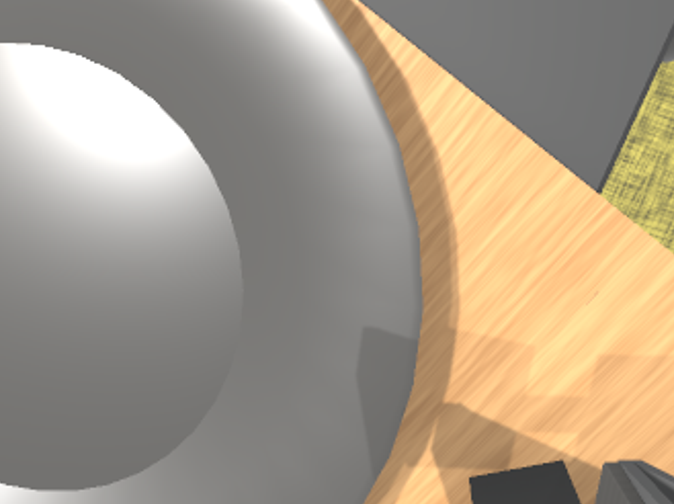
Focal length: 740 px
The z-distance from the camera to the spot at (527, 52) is 222 mm.
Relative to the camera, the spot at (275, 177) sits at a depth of 224 mm.
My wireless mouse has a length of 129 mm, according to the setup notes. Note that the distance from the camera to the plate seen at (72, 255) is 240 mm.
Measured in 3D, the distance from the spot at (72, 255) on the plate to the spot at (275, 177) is 75 mm.
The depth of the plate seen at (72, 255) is 240 mm.
